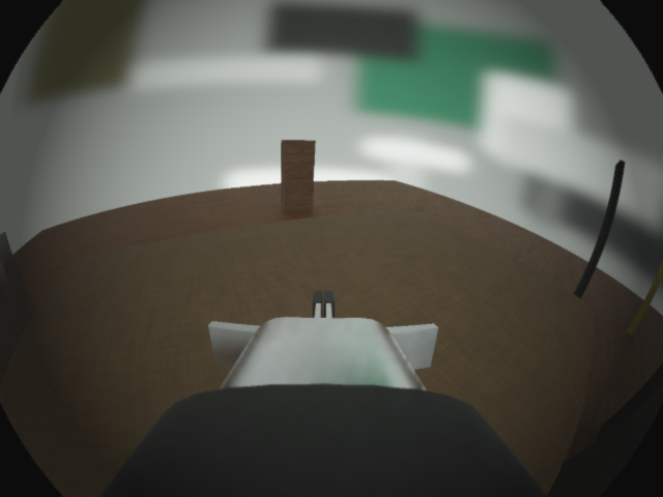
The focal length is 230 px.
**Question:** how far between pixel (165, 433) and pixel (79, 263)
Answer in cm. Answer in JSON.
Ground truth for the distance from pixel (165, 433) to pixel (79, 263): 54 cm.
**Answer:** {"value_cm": 54}

